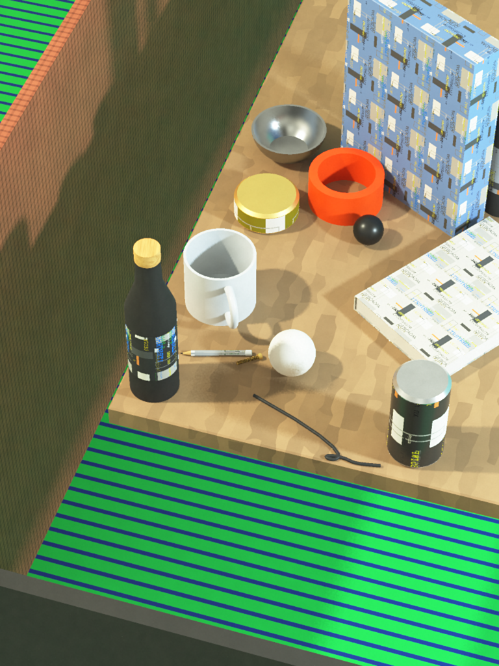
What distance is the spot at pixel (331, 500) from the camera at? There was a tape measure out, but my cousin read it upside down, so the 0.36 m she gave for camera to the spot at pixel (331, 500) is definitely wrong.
approx. 2.94 m

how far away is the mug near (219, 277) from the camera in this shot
approx. 2.31 m

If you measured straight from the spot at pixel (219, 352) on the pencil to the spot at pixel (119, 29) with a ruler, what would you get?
approx. 0.67 m

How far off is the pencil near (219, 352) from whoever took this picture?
approx. 2.22 m

